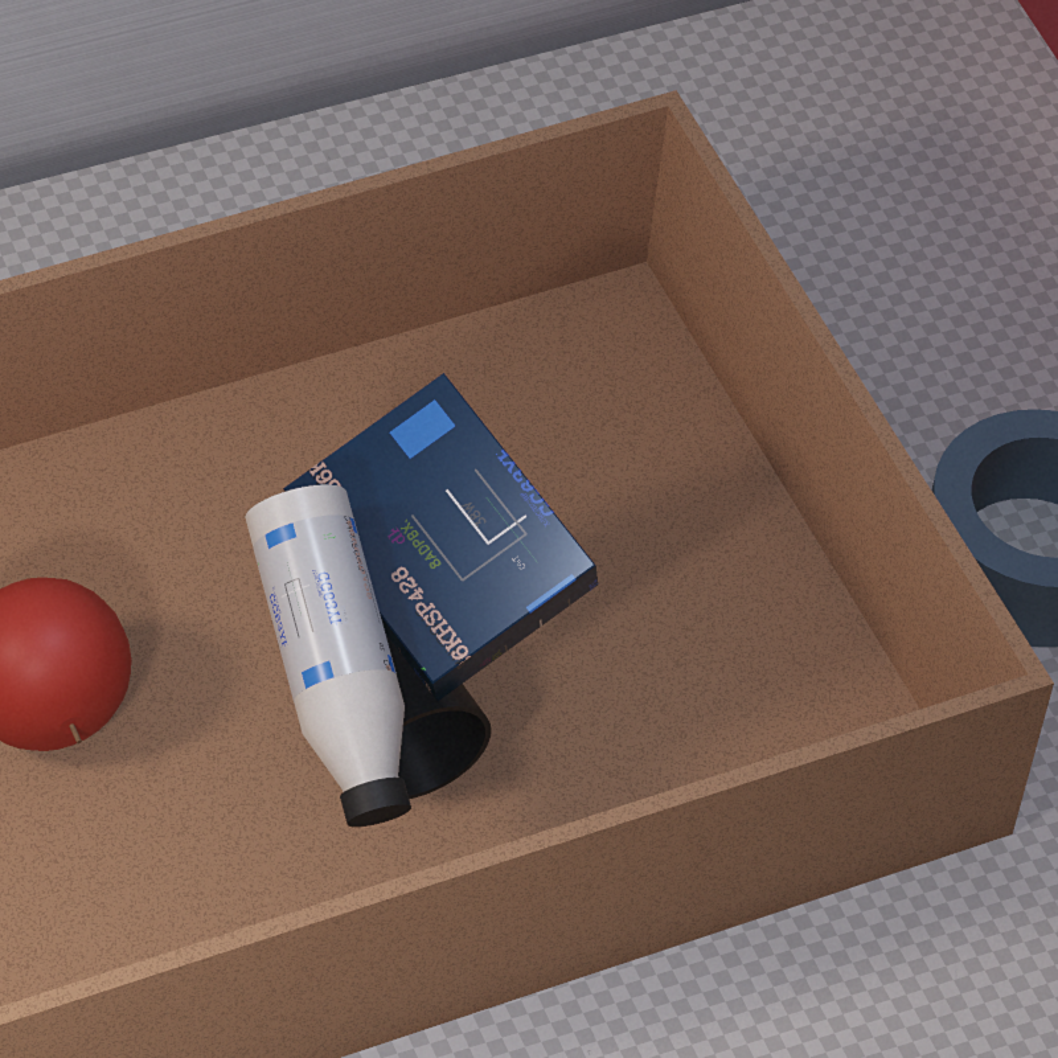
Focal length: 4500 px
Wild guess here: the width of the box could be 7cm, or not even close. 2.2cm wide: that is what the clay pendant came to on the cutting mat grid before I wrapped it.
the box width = 9cm.
